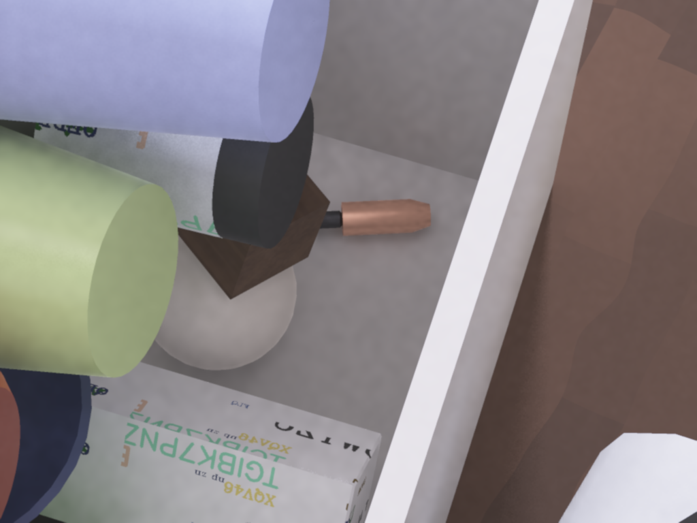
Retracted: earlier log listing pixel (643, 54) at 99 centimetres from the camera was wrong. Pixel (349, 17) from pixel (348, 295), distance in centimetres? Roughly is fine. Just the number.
11
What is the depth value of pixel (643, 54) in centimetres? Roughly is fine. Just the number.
87
